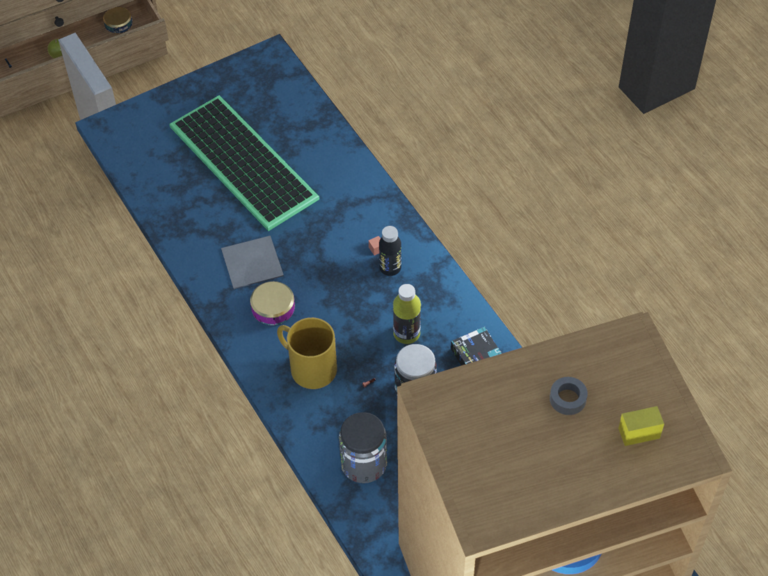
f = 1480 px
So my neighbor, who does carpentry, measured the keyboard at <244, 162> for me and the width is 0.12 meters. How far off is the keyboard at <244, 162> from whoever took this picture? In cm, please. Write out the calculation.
True size ~ 12.0 cm (from the question)
Edge pixels: (222, 182), (265, 142)
Apparent size = sqrt((265 - 222)**2 + (182 - 142)**2) = 59 px
Depth = focal length * true size / apparent size = 1480 * 12.0 / 59 = 301.0 cm
